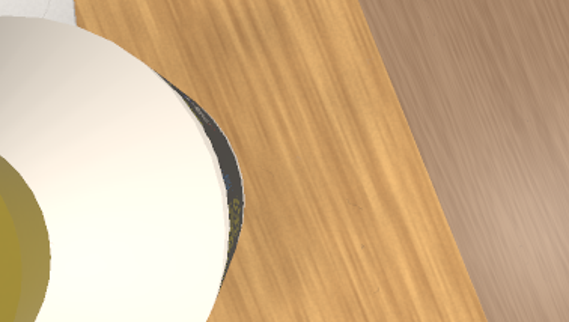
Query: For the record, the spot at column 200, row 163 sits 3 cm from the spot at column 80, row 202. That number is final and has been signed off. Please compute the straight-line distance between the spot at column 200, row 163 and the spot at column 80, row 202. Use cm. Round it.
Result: Straight line: 3 cm.
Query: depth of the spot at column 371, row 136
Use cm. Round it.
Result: 29 cm.
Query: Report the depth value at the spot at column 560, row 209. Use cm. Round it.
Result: That's 121 cm.
